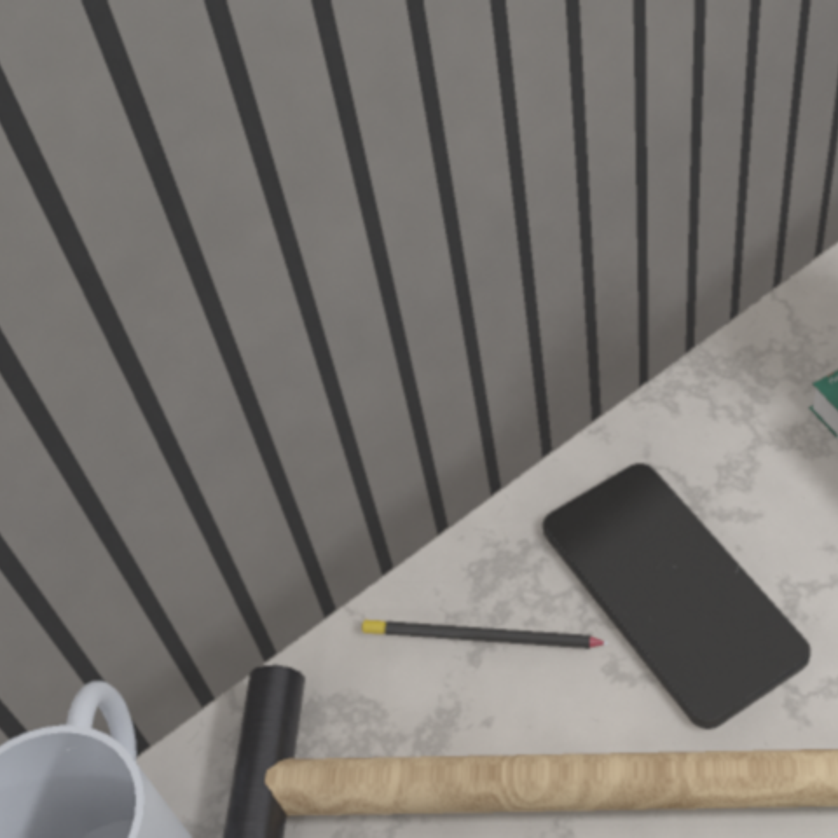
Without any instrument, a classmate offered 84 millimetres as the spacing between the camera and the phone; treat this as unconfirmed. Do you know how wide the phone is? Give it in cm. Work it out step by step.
Depth ≈ 67.8 cm
Edges: (622, 633), (726, 550)
Apparent size = √((726 - 622)² + (633 - 550)²) = 133 px
Focal length ≈ 1360 px
Actual size = depth × apparent size / focal length = 67.8 × 133 / 1360 = 6.6 cm
